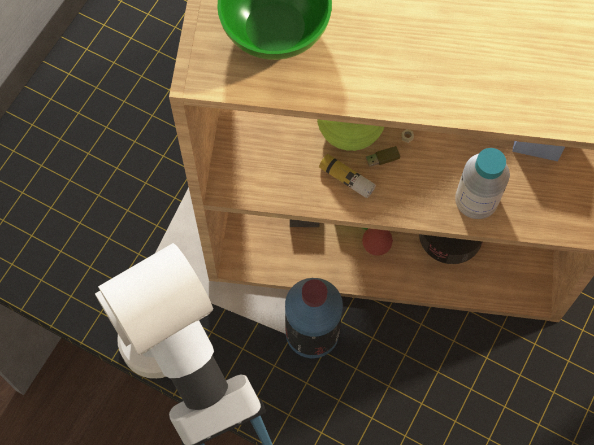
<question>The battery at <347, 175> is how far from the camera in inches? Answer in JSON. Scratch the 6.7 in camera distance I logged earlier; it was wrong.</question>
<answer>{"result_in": 47.5}</answer>
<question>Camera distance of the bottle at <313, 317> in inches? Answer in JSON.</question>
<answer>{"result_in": 50.8}</answer>
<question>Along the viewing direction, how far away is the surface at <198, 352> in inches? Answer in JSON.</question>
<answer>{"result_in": 40.7}</answer>
